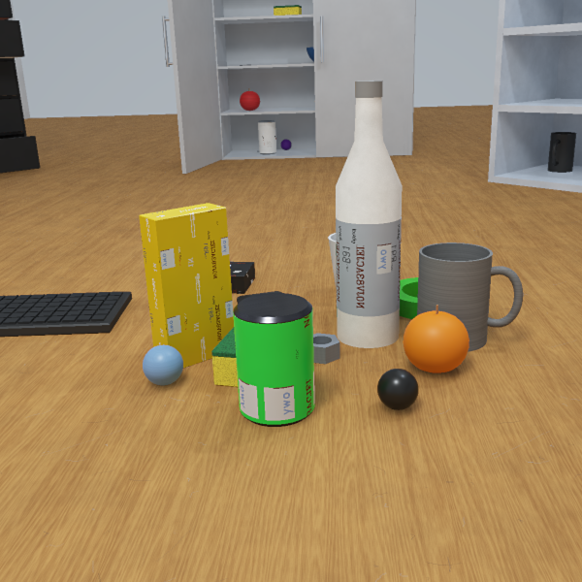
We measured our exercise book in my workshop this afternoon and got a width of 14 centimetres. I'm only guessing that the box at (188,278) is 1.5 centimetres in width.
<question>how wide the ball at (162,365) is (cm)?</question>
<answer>4.1 centimetres.</answer>
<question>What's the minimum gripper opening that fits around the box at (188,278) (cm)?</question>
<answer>9.3 centimetres.</answer>
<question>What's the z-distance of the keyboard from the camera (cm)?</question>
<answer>87.5 centimetres.</answer>
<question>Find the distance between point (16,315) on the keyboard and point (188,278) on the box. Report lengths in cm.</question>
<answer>30 centimetres.</answer>
